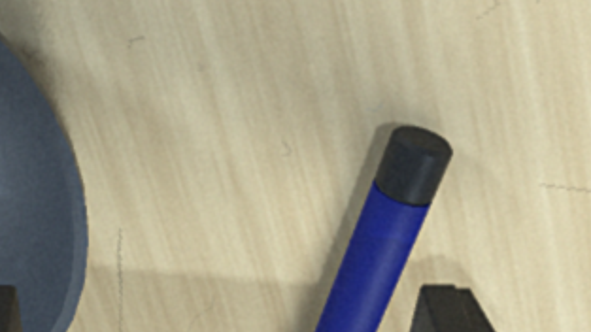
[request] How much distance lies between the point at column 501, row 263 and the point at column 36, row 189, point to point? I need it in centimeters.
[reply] 10.6cm
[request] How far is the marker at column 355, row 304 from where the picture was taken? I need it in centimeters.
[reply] 19cm
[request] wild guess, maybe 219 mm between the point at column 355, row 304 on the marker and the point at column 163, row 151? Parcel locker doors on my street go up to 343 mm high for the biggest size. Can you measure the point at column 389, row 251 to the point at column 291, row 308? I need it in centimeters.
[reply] 3.5cm
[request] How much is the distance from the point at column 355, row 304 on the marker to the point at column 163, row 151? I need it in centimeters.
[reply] 5.5cm
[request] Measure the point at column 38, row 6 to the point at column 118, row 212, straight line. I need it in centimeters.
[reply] 5.2cm
